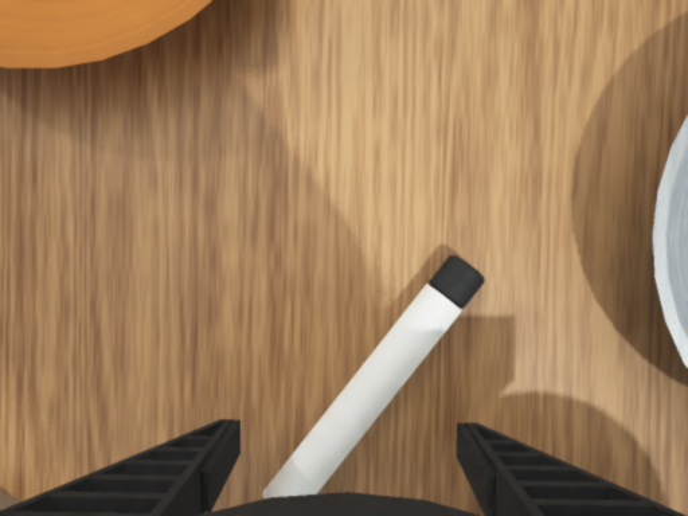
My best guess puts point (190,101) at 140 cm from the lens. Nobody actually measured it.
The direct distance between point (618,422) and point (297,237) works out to 11.4 cm.
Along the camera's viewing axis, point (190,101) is 15.1 cm out.
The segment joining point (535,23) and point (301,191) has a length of 8.7 cm.
